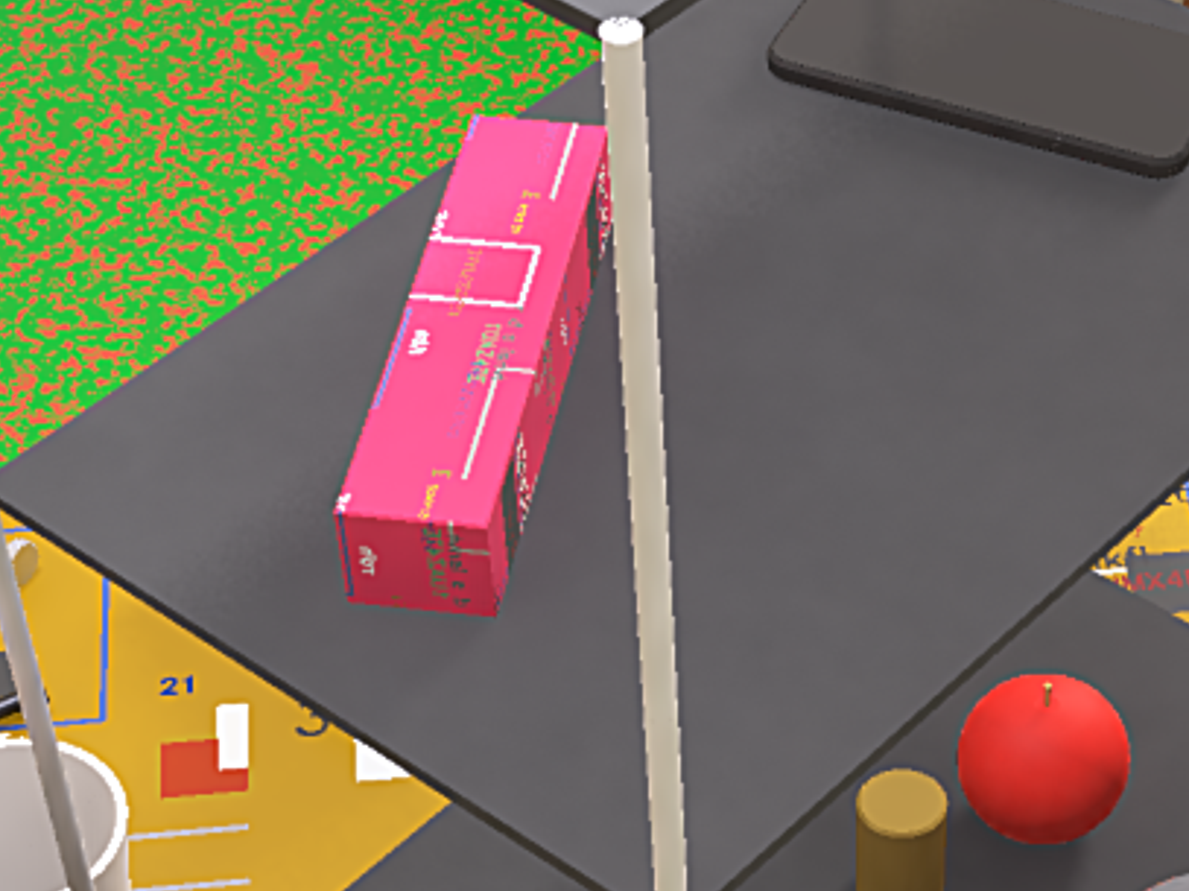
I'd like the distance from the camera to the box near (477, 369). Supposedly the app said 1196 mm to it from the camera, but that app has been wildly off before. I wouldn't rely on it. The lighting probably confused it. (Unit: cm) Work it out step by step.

Real span: about 5.1 cm
Edge pixels: (397, 341), (562, 389)
Span in the image = sqrt((562 - 397)^2 + (389 - 341)^2) = 172 px
Focal length: about 3390 px
Distance = focal length * real span / span in the image = 3390 * 5.1 / 172 = 100.5 cm
